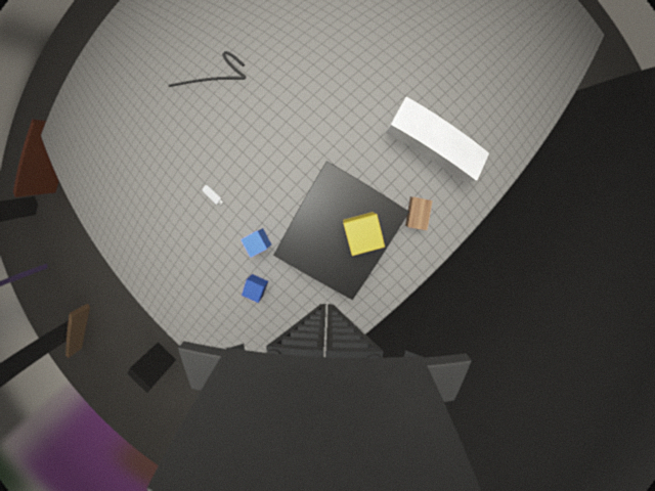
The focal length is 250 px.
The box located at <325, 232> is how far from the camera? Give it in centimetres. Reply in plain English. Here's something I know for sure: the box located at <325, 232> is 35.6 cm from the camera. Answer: It's 35.6 cm.
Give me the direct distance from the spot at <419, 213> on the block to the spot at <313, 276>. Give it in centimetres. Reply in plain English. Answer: I get 18.4 cm.
